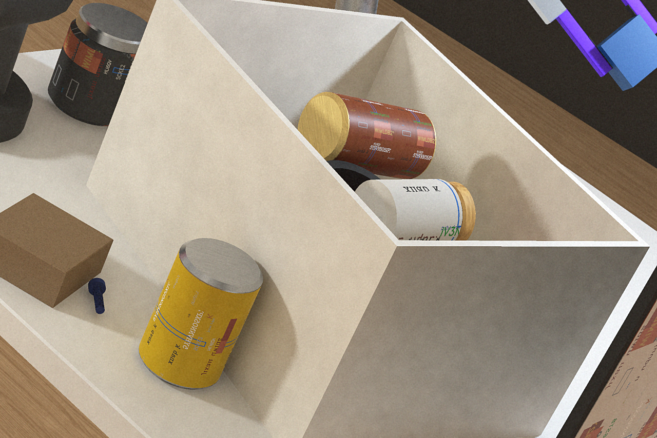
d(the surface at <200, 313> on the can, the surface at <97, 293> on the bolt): 0.4 feet
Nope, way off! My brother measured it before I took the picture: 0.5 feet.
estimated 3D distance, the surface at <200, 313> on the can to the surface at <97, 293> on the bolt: 0.5 feet
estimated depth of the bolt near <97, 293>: 5.3 feet
